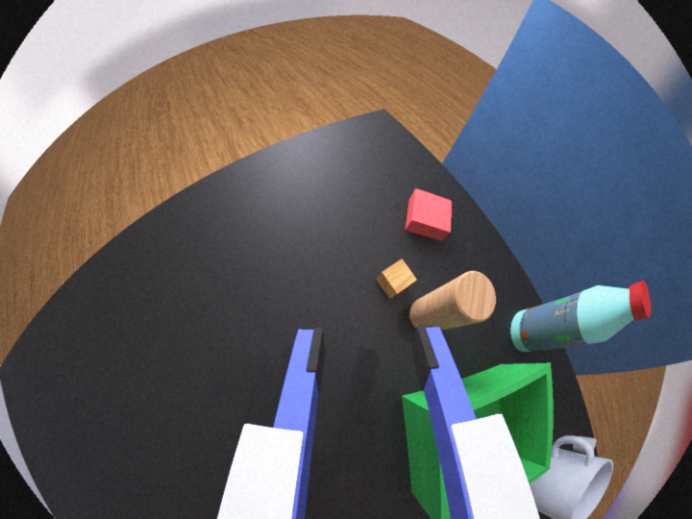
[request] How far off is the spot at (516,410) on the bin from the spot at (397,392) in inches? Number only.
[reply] 5.3
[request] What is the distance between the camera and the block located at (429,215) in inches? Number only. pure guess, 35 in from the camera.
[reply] 9.5
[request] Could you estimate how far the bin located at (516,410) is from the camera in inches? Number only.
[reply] 6.7
